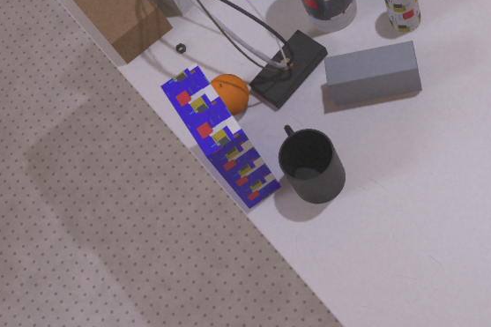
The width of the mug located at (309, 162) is 0.09 m.
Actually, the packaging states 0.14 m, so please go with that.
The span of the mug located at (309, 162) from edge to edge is 0.14 m.
